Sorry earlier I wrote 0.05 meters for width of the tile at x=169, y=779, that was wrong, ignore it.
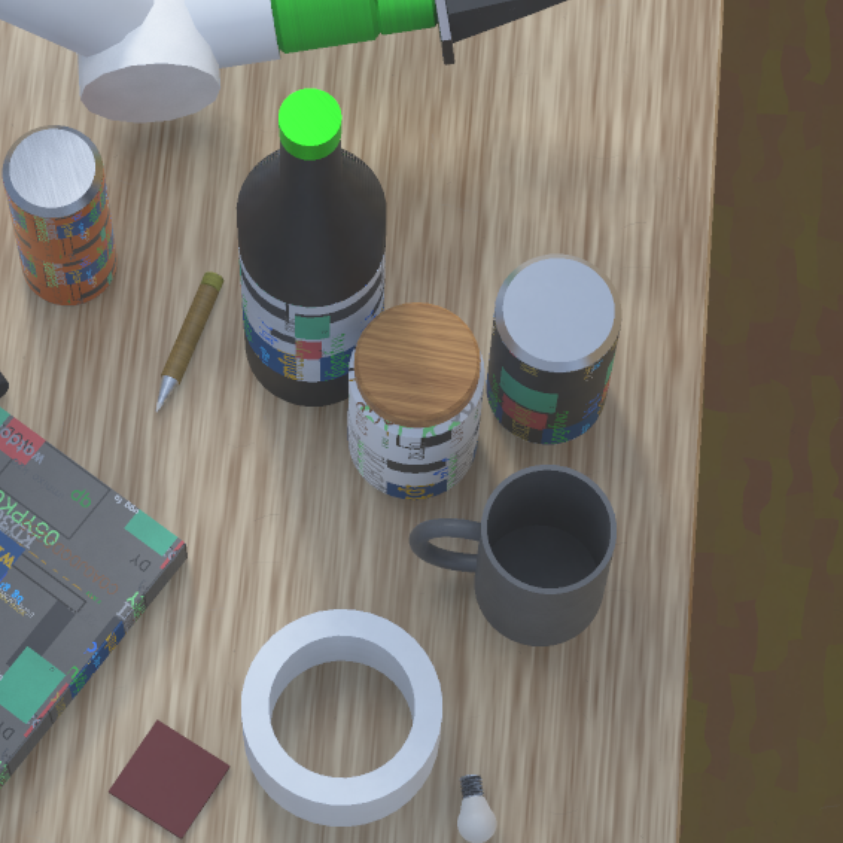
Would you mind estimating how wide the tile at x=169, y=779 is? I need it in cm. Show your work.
Distance ≈ 191.0 cm
Endpoints: (134, 755), (204, 802)
Apparent size = √((204 − 134)² + (802 − 755)²) = 84 px
Focal length ≈ 3630 px
Real size = distance × apparent size / focal length = 191.0 × 84 / 3630 = 4.4 cm
